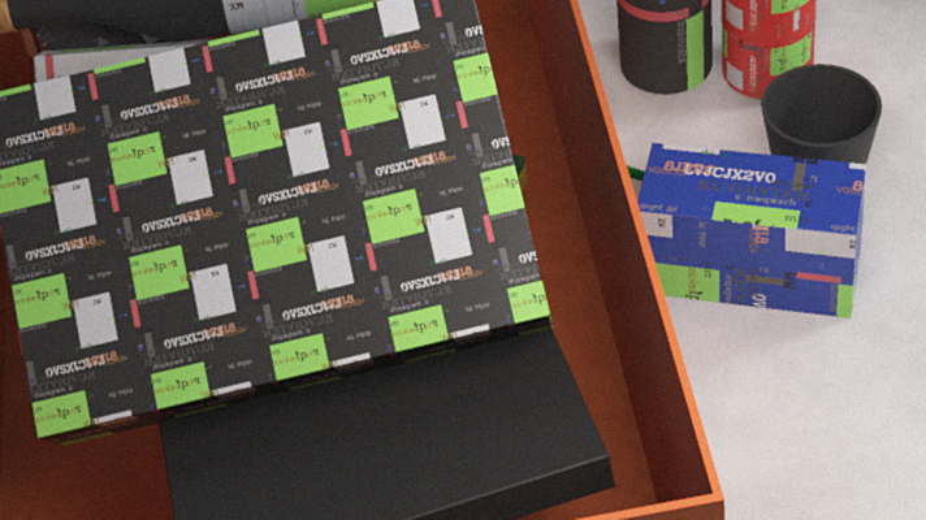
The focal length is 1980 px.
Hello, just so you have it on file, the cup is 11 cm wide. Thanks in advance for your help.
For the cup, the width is 11 cm.
